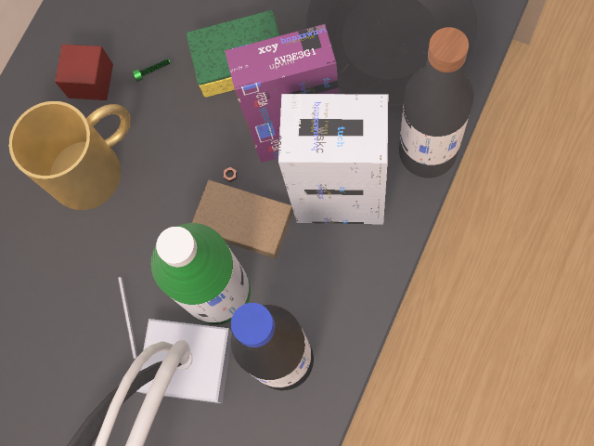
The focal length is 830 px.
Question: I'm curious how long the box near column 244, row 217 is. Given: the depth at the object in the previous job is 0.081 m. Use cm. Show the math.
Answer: Distance from the camera: about 83.8 cm
Edges: (198, 204), (285, 232)
Apparent size = sqrt((285 - 198)^2 + (232 - 204)^2) = 91 px
Physical size = distance from the camera * apparent size / focal length = 83.8 * 91 / 830 = 9.2 cm
